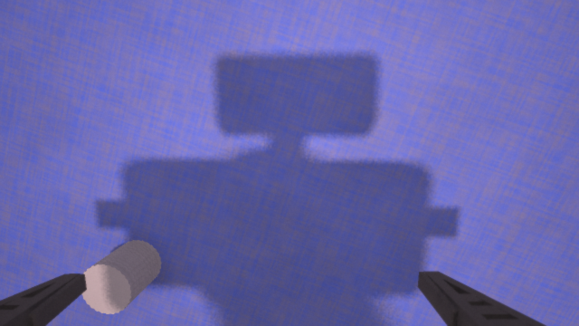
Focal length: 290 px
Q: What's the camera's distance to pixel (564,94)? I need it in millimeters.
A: Maybe 147mm.
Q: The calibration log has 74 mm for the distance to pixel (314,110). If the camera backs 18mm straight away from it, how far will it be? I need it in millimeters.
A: That would be 92mm.
